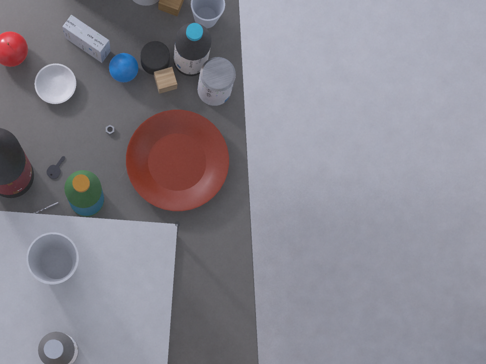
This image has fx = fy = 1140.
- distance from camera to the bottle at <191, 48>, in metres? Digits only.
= 2.08
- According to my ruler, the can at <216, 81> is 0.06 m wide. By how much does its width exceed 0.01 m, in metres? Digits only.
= 0.05
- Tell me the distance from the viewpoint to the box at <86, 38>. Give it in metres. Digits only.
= 2.03
